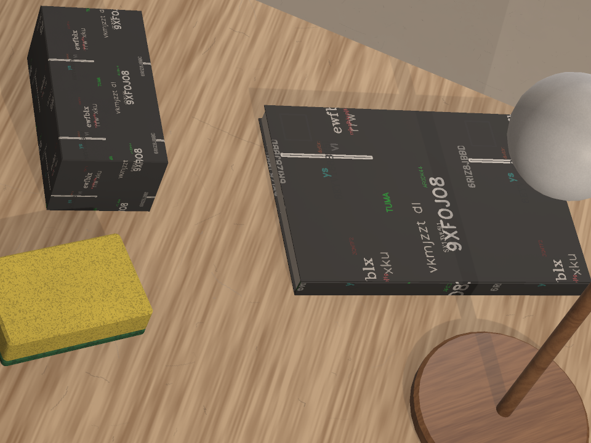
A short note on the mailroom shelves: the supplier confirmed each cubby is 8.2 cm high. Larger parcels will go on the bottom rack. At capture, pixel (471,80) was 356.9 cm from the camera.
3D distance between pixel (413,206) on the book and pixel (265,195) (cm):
14.4
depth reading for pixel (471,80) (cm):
356.9
